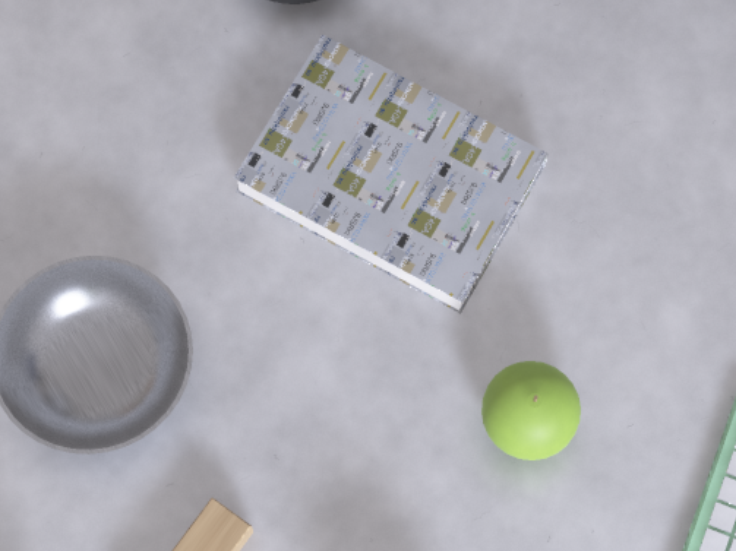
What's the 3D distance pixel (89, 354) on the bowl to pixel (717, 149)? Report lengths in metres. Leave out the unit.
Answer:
0.47
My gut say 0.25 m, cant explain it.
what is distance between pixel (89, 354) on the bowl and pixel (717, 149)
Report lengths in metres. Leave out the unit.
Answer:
0.47
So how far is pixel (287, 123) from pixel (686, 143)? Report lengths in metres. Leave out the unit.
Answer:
0.29
